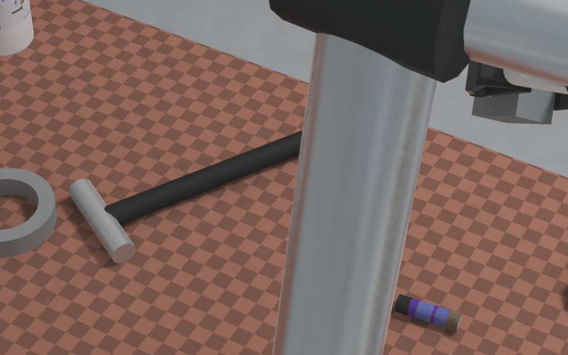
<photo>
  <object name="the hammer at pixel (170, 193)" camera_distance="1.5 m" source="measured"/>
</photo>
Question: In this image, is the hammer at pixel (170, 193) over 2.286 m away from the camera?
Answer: No.

